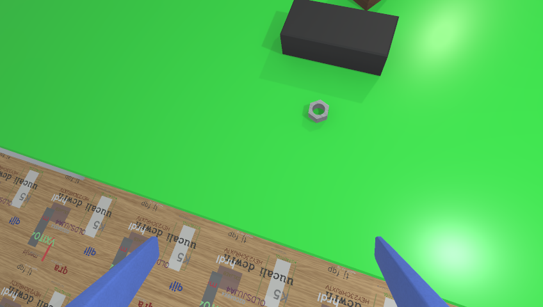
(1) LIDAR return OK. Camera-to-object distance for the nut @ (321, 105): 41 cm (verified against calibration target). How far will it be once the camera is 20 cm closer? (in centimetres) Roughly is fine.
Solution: 21 cm
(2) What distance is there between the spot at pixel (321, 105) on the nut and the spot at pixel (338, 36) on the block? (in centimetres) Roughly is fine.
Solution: around 9 cm
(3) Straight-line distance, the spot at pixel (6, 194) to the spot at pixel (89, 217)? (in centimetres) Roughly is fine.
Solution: around 46 cm
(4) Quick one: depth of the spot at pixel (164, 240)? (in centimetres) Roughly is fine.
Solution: around 127 cm
